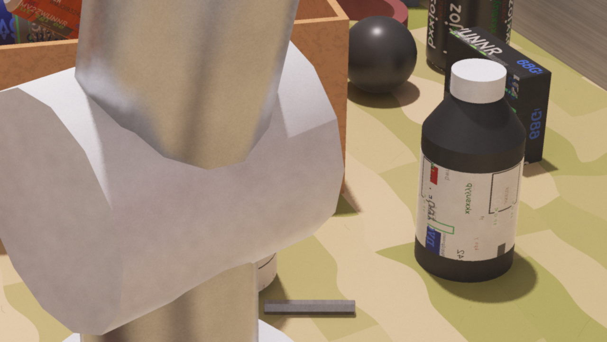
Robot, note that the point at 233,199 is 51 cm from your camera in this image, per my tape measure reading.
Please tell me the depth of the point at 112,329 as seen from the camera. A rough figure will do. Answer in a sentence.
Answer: The point at 112,329 has a depth from the camera of 52 cm.
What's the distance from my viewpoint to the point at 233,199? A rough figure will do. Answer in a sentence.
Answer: The point at 233,199 has a depth from the camera of 51 cm.
